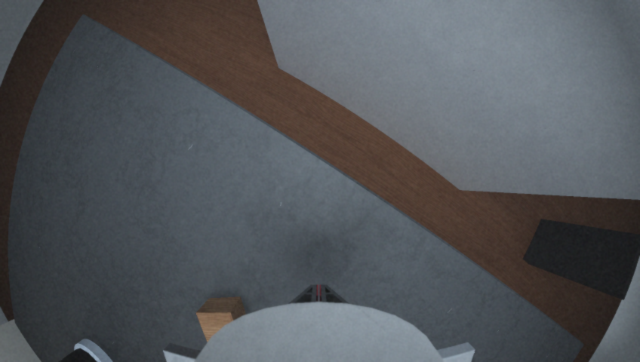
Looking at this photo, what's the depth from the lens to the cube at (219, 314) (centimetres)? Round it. 16 cm
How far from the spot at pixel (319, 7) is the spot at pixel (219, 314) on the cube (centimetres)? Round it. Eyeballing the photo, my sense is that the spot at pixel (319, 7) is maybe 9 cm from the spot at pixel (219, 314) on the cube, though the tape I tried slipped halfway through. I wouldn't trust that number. 65 cm
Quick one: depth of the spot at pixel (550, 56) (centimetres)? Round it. 23 cm
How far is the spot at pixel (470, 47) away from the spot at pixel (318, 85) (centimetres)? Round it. 78 cm
